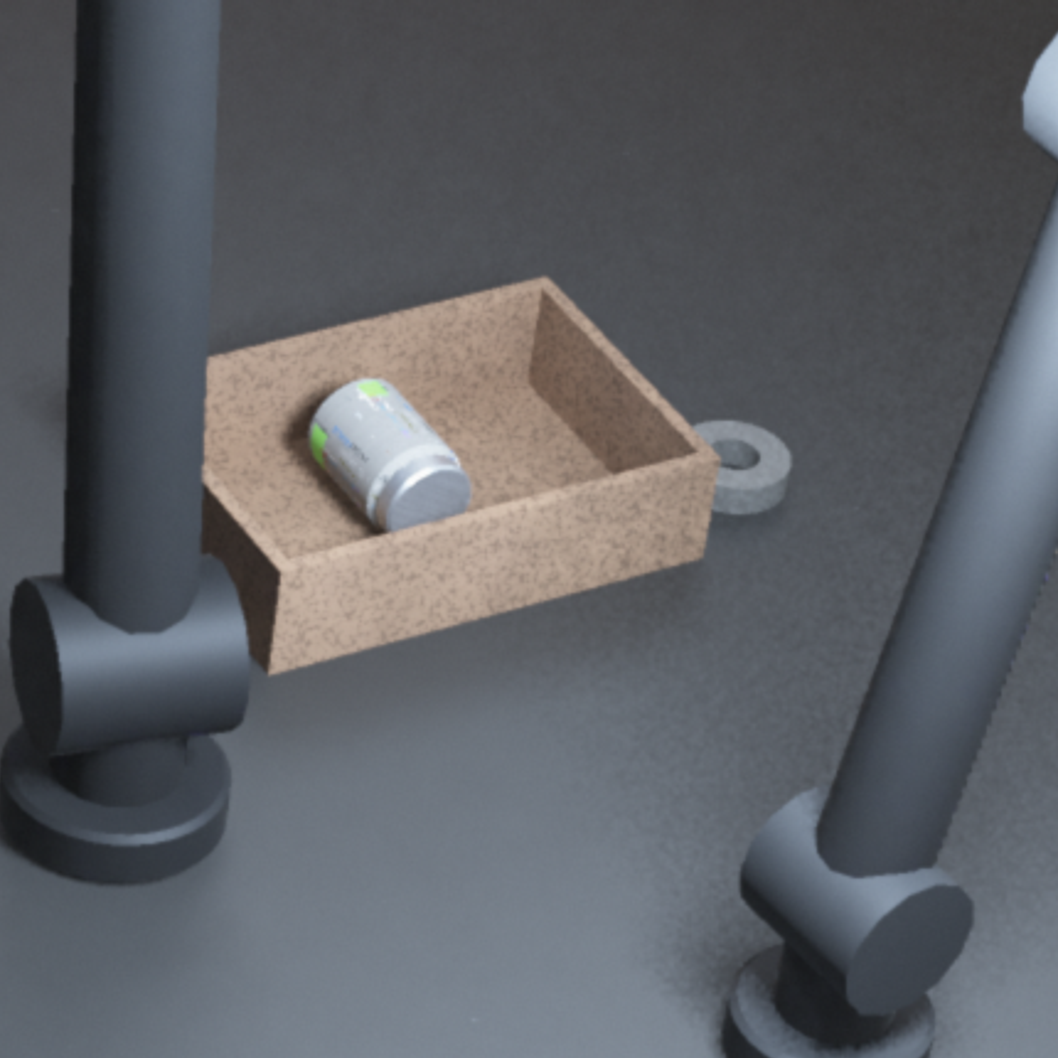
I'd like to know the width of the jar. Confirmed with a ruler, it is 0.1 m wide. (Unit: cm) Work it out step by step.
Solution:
Real size ≈ 10.0 cm (as stated)
Answer: 10.0 cm
